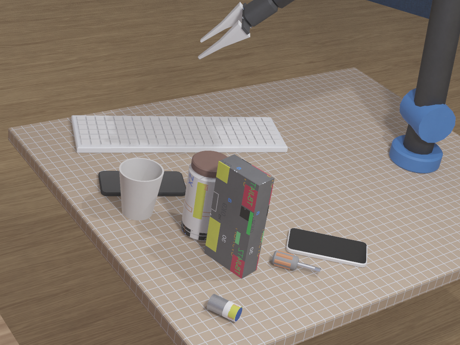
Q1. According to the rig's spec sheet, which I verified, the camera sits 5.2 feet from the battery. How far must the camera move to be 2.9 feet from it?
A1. 2.3 feet

